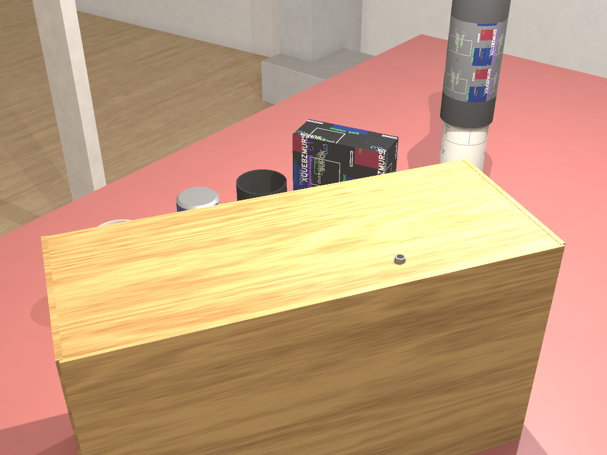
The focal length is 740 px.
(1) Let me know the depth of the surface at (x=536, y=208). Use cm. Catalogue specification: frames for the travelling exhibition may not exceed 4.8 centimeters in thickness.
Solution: 133
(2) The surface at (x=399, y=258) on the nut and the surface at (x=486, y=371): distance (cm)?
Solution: 18.6
